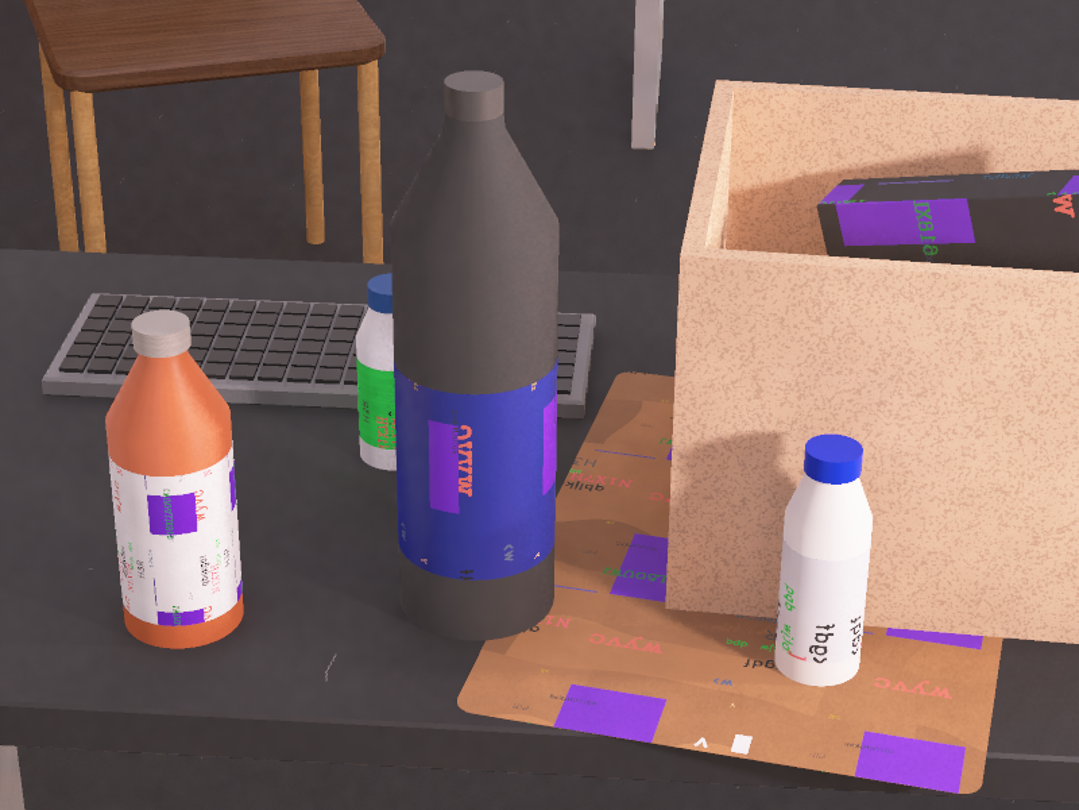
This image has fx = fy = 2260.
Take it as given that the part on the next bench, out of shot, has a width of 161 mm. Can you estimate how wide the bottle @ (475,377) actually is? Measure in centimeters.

For the bottle @ (475,377), the width is 8.5 cm.

